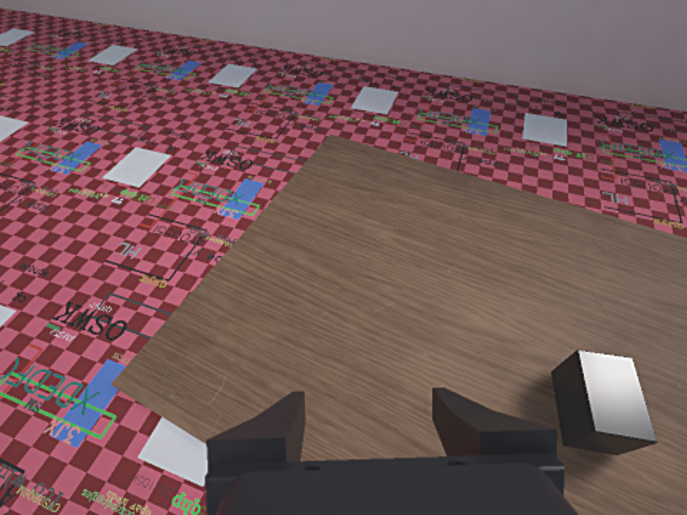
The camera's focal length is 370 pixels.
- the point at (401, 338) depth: 297 mm
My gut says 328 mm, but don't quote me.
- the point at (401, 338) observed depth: 297 mm
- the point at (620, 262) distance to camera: 338 mm
